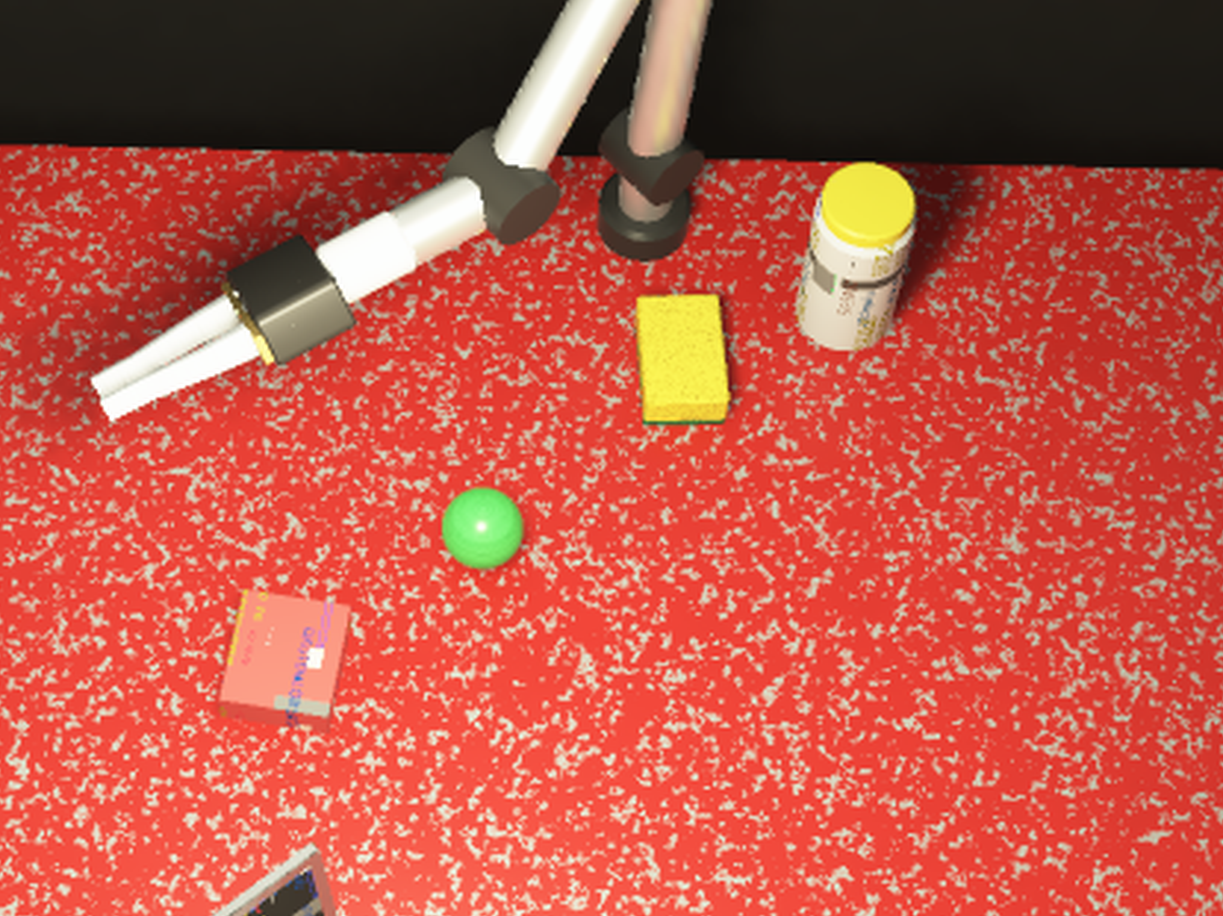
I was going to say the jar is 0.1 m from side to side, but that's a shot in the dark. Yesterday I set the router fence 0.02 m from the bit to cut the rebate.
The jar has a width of 0.07 m.
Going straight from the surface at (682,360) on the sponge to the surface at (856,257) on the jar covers 0.15 m.
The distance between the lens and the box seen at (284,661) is 2.1 m.
